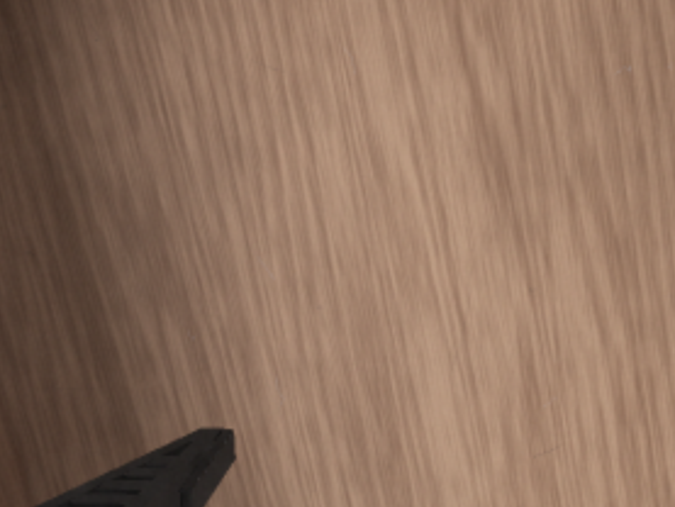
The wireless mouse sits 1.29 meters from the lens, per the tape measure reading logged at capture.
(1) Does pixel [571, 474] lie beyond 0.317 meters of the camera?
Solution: no
